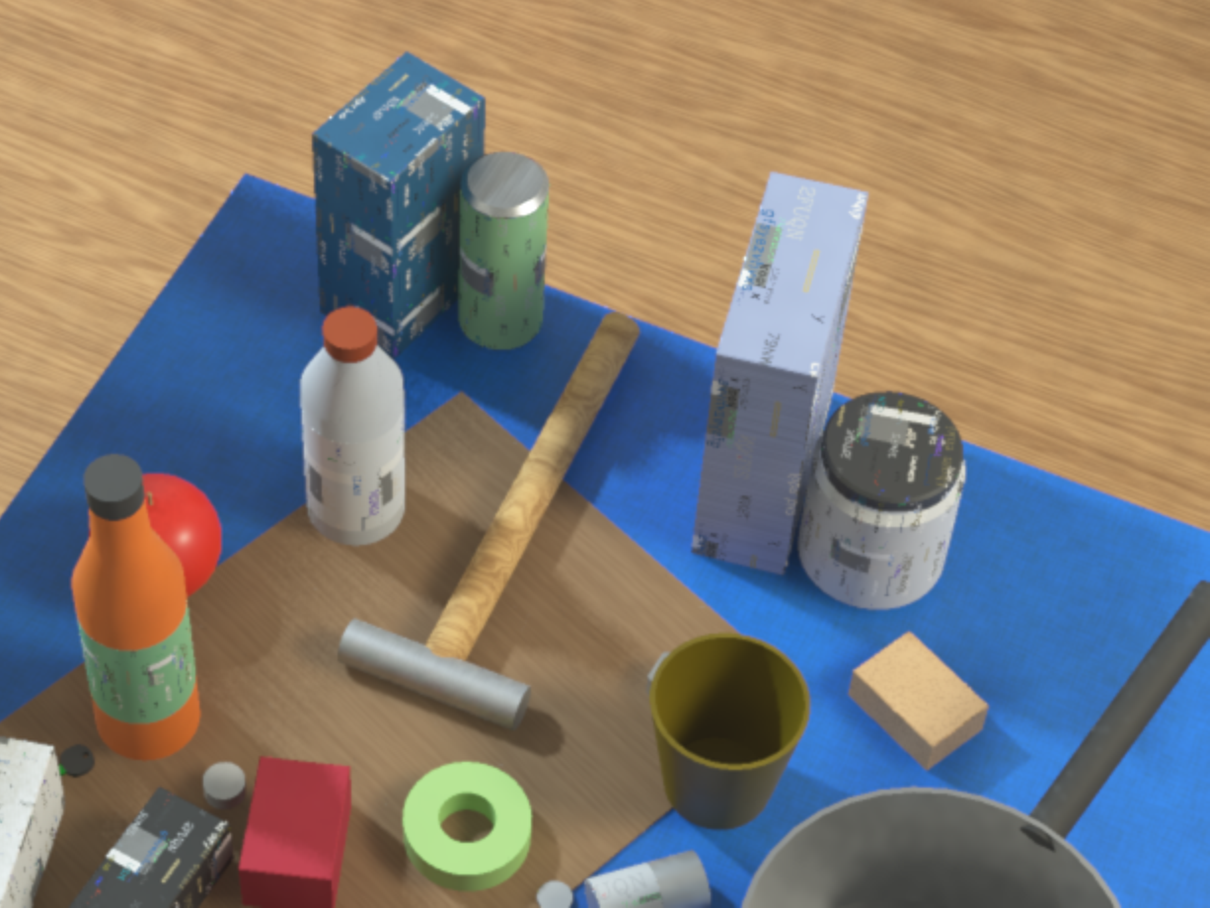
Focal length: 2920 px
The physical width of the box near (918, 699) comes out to 0.2 feet.
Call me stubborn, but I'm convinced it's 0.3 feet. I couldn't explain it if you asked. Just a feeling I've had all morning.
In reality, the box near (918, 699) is 0.2 feet wide.
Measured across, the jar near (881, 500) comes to 0.3 feet.
